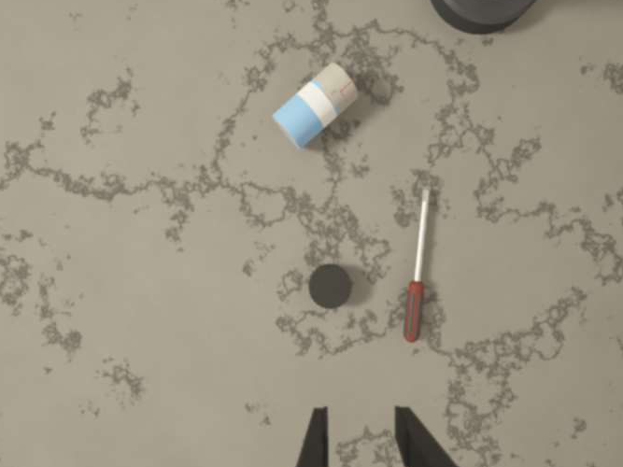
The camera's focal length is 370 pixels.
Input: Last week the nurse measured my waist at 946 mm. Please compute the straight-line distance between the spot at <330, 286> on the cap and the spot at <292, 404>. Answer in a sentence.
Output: It's about 114 mm.
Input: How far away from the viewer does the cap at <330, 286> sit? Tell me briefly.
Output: Roughly 298 mm from the viewpoint.
